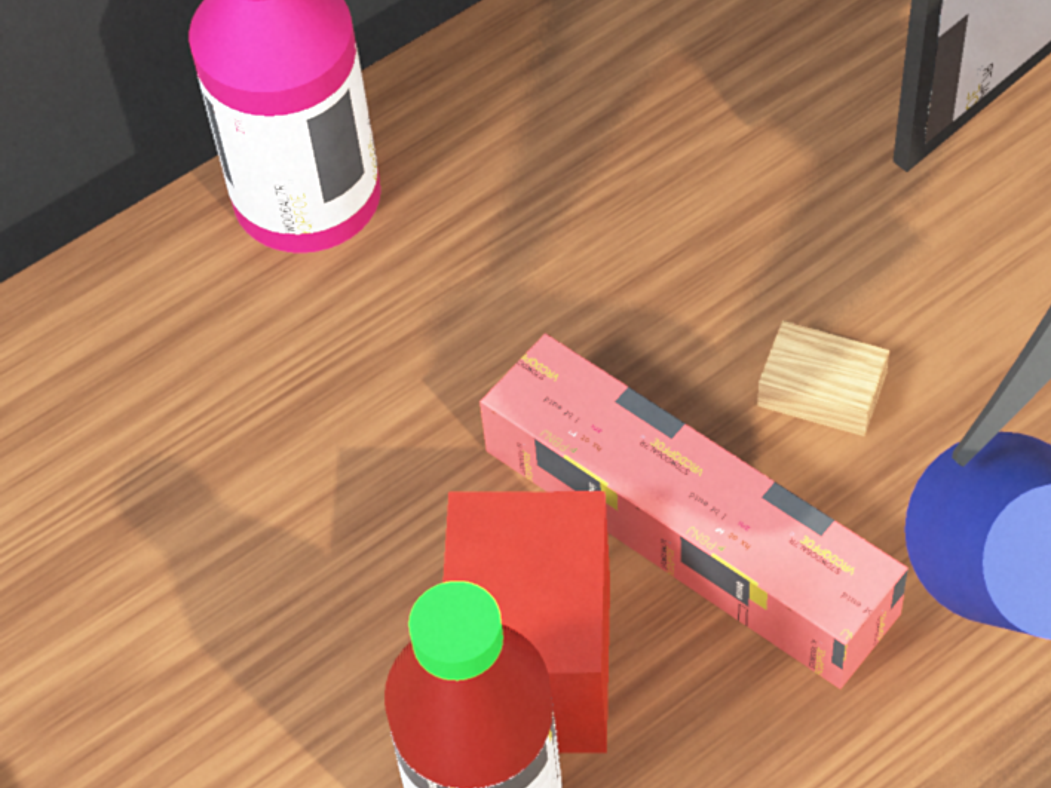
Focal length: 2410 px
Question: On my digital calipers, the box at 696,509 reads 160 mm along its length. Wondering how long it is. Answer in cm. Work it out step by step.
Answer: Real span = 16.0 cm (as stated)
No estimate is needed, so the answer is 16.0 cm.
